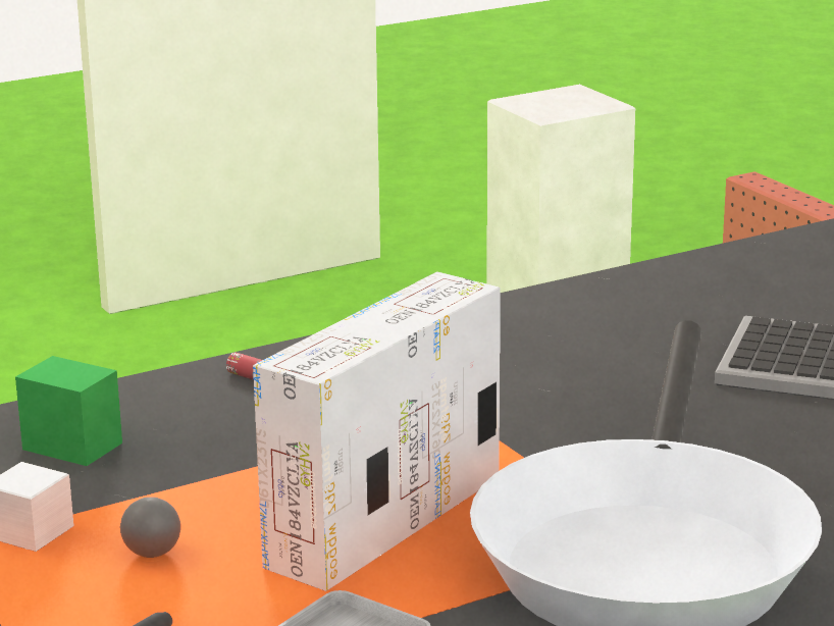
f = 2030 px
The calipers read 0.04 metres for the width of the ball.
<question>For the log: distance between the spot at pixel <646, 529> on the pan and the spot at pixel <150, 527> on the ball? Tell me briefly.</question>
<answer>0.34 metres</answer>
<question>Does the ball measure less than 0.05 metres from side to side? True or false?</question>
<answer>True</answer>
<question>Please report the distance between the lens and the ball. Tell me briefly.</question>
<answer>1.38 metres.</answer>
